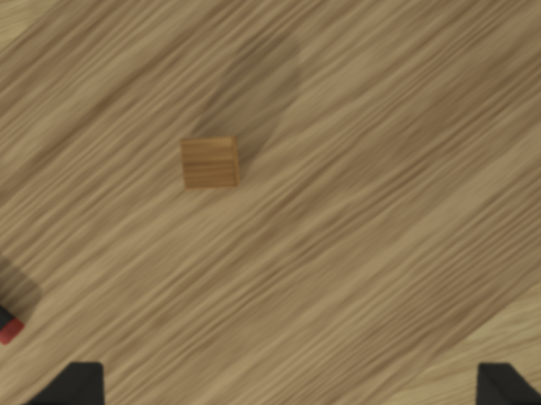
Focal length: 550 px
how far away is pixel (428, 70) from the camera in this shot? Approx. 0.387 meters
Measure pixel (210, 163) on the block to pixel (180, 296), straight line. Approx. 0.111 meters
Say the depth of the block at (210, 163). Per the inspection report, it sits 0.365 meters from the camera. 0.365 meters
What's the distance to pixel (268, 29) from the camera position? Approx. 0.387 meters
